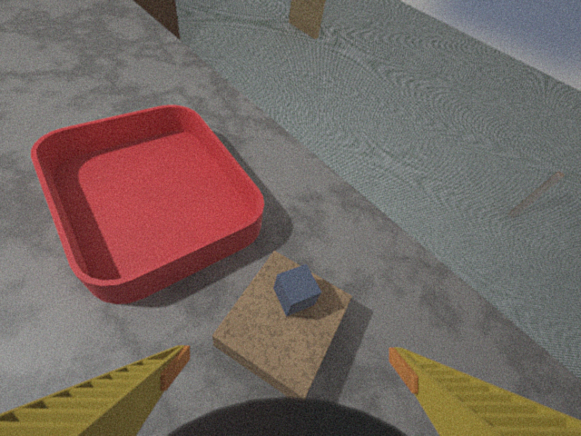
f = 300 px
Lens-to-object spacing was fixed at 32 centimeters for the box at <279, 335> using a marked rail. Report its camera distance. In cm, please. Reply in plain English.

32 centimeters from the camera.

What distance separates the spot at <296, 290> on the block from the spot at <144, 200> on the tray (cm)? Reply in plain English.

Straight line: 27.3 centimeters.

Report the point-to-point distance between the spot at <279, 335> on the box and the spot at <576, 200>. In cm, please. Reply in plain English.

I get 294 centimeters.

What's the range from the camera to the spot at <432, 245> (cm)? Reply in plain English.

Depth: 180.5 centimeters.

